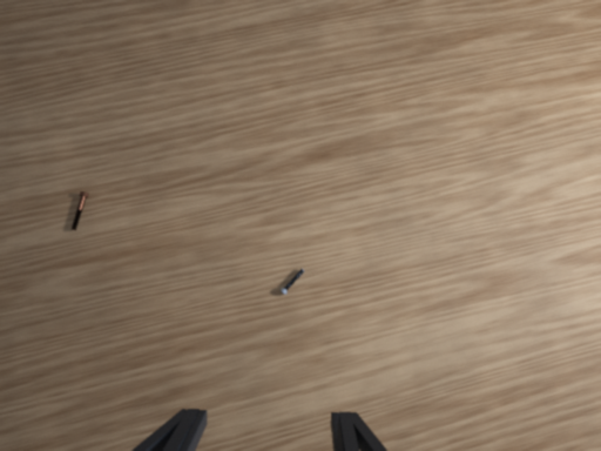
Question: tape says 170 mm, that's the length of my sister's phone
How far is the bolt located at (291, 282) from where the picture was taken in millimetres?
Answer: Maybe 341 mm.

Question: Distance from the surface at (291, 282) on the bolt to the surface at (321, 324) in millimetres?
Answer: ~48 mm

